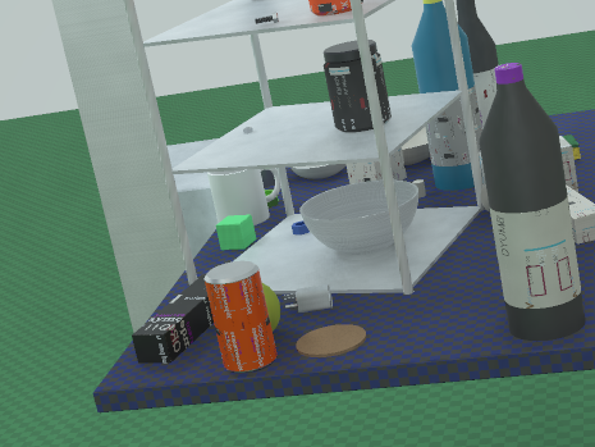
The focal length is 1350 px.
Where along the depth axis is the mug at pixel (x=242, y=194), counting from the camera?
2.15 meters
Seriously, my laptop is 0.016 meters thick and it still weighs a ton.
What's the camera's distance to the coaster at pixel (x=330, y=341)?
1.64 meters
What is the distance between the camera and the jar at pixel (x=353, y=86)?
1.83 meters
